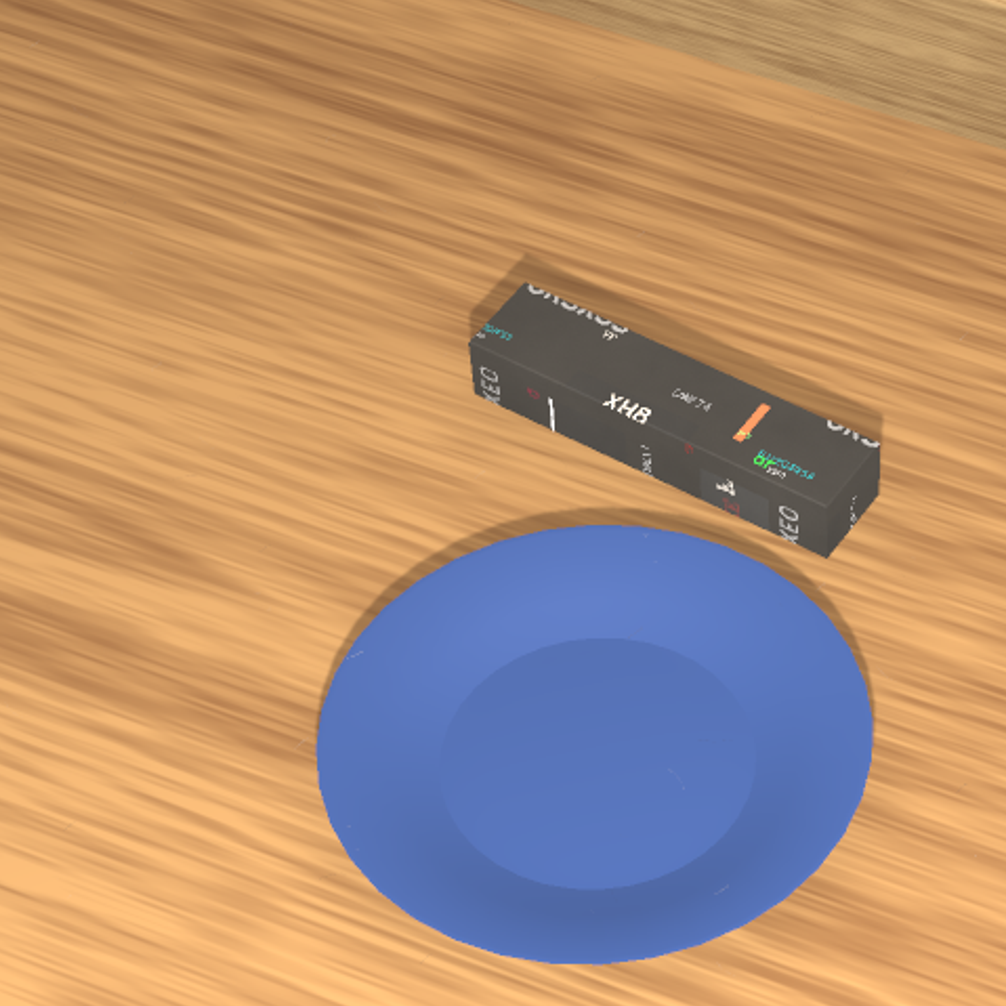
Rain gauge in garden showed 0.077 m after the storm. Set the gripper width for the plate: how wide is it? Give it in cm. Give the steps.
Depth ≈ 156.2 cm
Edges: (318, 744), (870, 744)
Size in pixels = 870 - 318 = 552 px
Focal length ≈ 3670 px
True size = depth * size in pixels / focal length = 156.2 * 552 / 3670 = 23.5 cm
